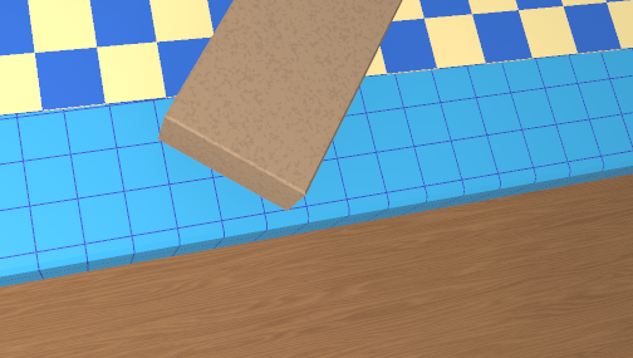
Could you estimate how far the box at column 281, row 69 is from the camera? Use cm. About 26.1cm
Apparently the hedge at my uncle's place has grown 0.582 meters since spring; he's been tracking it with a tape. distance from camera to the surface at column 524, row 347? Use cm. About 102.4cm
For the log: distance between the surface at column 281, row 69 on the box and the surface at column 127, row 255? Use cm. About 8.4cm
